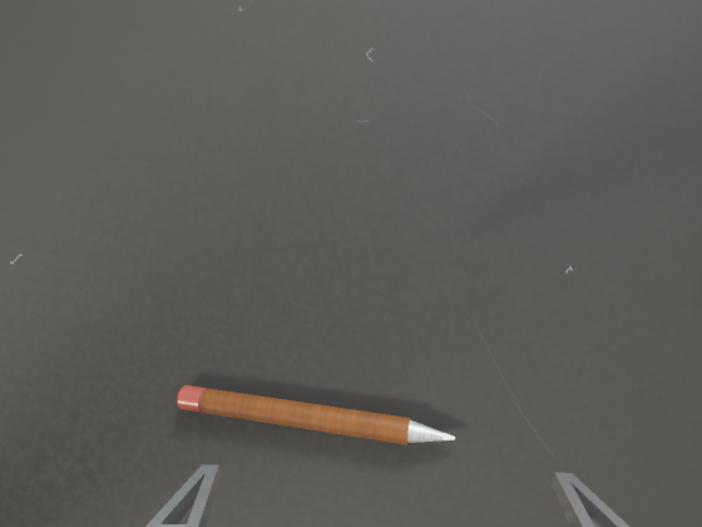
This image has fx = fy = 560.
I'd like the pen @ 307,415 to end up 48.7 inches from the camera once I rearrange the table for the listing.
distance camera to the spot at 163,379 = 8.7 inches.
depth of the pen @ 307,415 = 7.9 inches.
